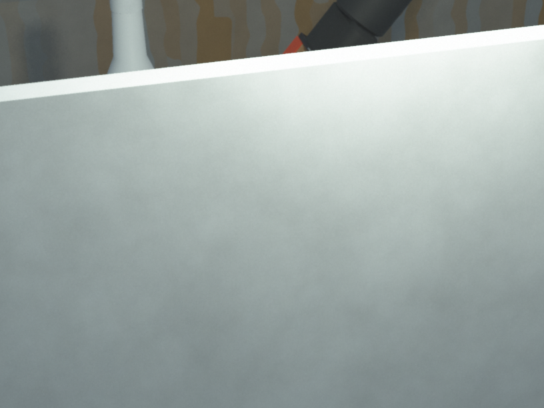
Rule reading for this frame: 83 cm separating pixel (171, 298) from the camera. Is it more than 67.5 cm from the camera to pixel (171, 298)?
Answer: yes
